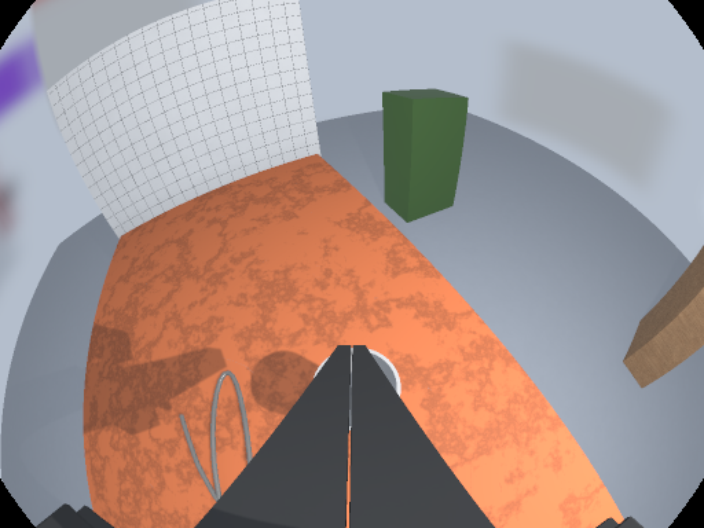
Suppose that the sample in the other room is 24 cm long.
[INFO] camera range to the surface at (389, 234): 45 cm
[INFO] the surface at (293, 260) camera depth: 43 cm
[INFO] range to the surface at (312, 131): 68 cm
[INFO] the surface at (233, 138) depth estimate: 59 cm
